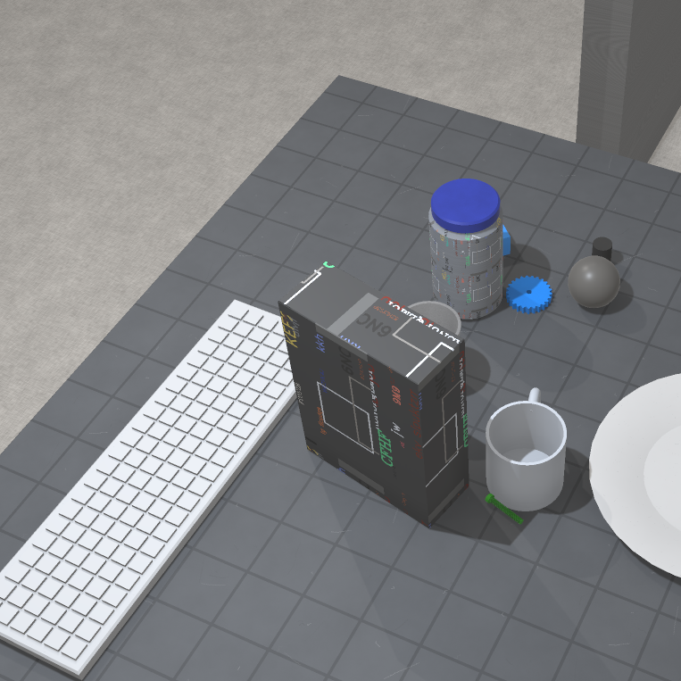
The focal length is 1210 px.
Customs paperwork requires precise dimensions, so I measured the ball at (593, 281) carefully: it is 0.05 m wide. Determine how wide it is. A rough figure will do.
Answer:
0.05 m.
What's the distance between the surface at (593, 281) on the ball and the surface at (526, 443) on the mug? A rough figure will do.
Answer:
0.19 m.
